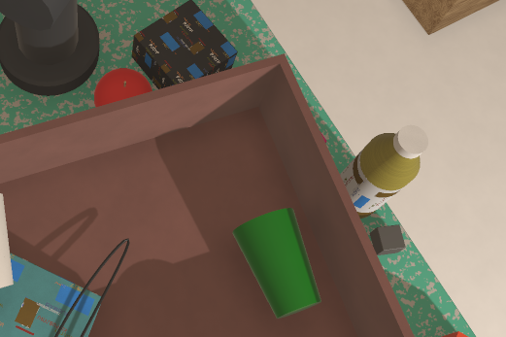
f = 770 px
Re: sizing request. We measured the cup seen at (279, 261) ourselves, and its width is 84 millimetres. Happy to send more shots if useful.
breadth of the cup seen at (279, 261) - 84 millimetres
